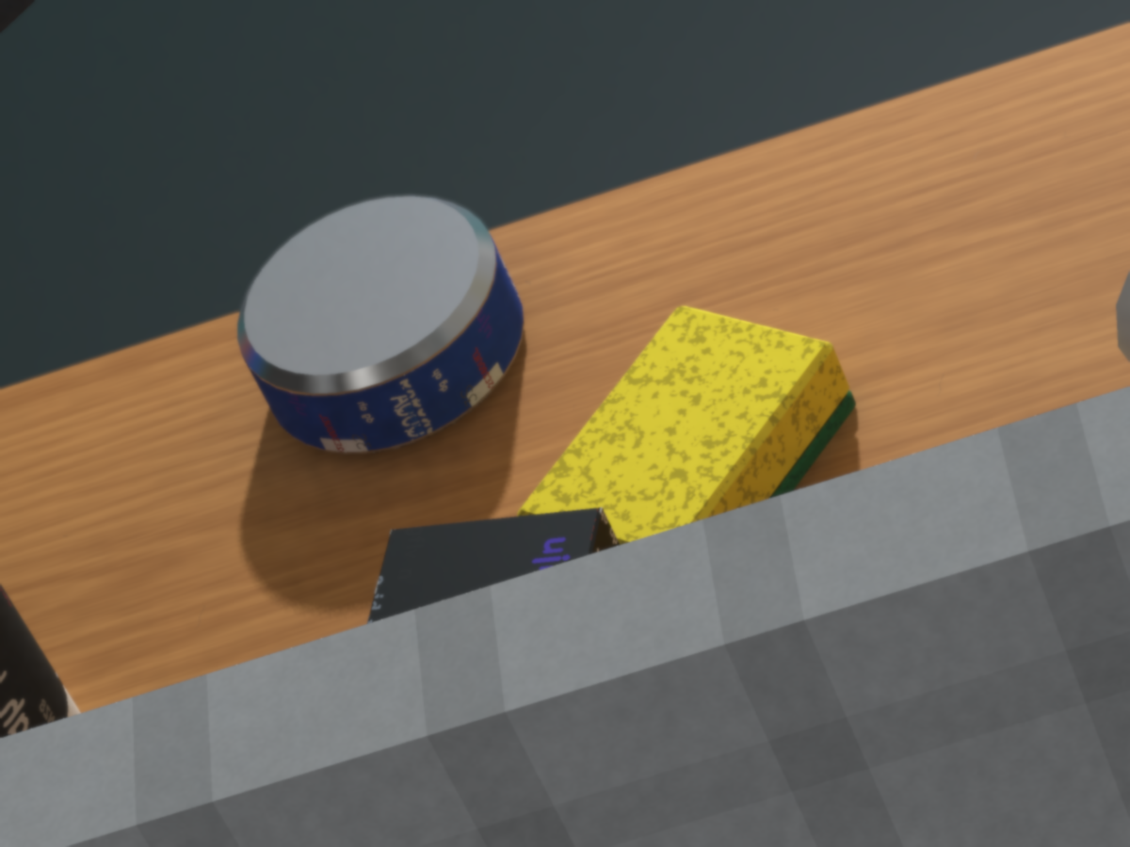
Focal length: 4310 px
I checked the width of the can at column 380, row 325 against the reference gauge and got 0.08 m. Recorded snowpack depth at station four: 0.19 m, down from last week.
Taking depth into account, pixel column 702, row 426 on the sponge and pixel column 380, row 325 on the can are 0.11 m apart.
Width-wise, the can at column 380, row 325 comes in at 0.08 m.
